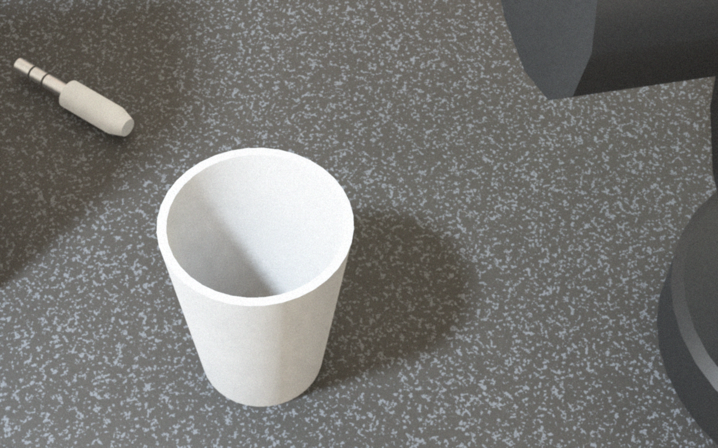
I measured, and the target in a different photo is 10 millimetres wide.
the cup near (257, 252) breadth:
62 millimetres.
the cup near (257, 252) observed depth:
537 millimetres.
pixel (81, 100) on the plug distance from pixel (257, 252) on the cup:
125 millimetres.
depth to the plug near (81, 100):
608 millimetres.
